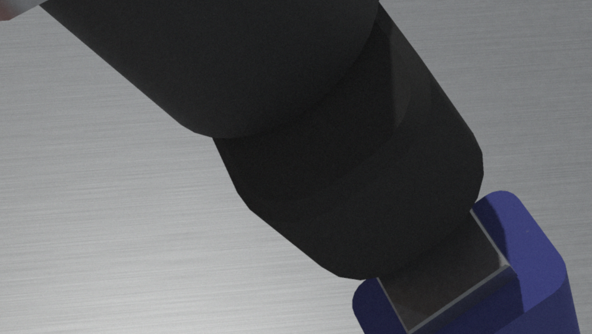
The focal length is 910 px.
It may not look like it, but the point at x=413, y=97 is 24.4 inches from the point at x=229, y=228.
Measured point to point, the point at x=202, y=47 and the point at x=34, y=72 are 35.4 inches apart.
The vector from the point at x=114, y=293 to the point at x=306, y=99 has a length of 22.8 inches.
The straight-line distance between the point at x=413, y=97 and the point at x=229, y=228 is 24.4 inches.
